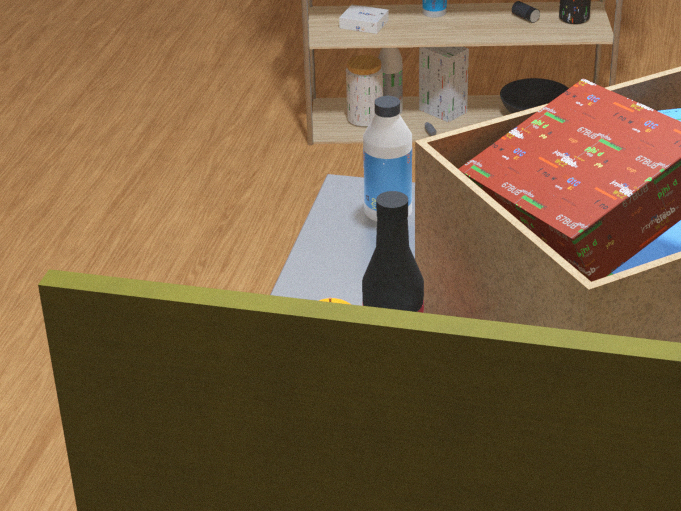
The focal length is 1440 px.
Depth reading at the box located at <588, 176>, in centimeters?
About 135.2 centimetres.
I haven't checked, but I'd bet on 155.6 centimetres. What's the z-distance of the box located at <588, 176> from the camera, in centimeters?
About 135.2 centimetres.
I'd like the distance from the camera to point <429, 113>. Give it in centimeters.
About 346.9 centimetres.
